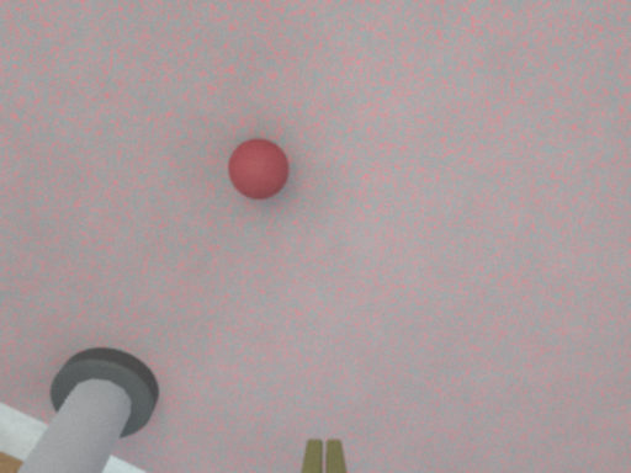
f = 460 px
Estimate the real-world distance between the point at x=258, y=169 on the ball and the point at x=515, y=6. ~203 millimeters
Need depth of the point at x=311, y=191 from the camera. ~352 millimeters
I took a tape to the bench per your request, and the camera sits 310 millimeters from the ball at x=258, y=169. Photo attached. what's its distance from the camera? 310 millimeters
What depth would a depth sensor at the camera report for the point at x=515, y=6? ~313 millimeters
